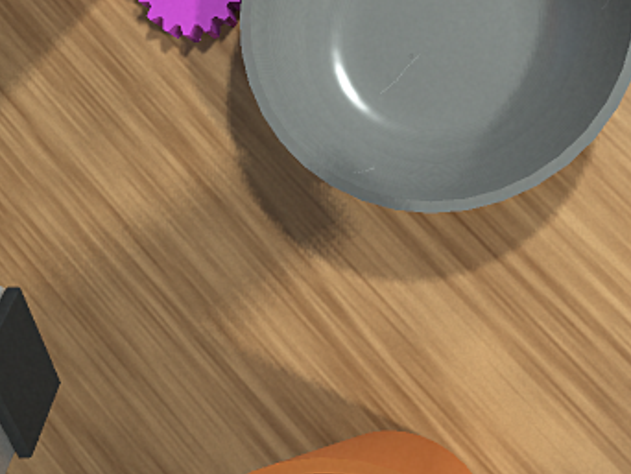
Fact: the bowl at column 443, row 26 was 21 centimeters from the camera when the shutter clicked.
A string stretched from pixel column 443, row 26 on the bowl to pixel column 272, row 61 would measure 5 centimeters.
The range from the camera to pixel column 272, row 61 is 20.7 centimeters.
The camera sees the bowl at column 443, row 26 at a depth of 21 centimeters.
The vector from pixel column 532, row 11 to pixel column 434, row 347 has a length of 9.8 centimeters.
